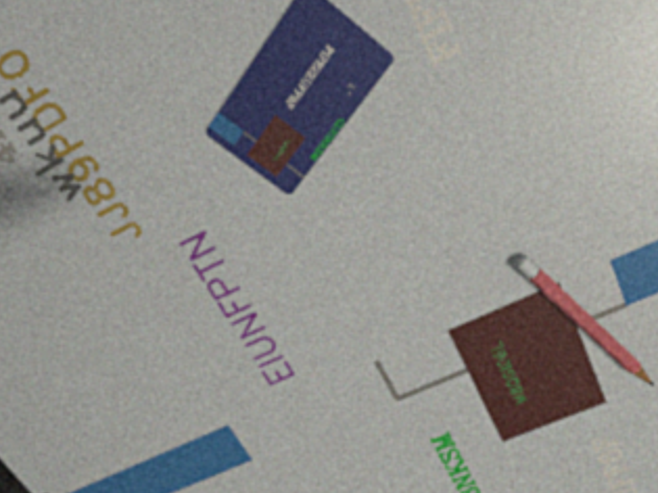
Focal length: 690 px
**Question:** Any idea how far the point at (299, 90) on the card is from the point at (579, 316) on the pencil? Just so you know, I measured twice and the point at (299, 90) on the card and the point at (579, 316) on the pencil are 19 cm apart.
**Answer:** 19 cm

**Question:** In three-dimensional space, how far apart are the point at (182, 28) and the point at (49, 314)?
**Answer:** 17.4 cm

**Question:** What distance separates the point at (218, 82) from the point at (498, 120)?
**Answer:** 13.6 cm

